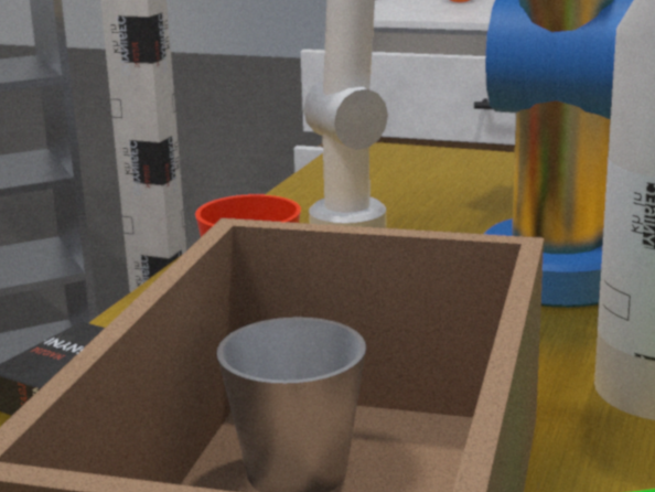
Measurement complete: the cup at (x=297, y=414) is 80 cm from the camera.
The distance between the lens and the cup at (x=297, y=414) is 80 cm.
